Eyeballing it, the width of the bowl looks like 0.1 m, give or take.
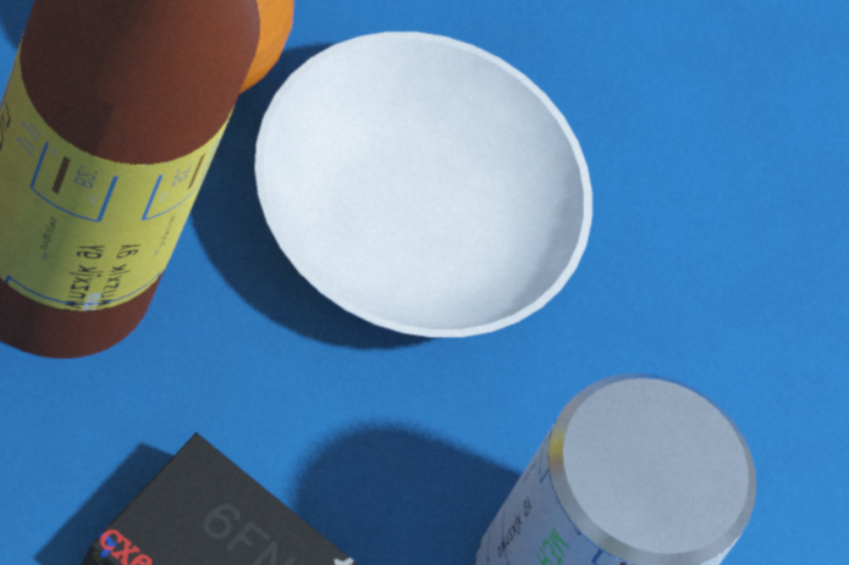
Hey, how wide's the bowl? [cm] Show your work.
Depth ≈ 166.3 cm
Edge pixels: (268, 107), (578, 262)
Apparent span = sqrt((578 - 268)^2 + (262 - 107)^2) = 347 px
Focal length ≈ 4460 px
Physical span = depth * apparent span / focal length = 166.3 * 347 / 4460 = 12.9 cm
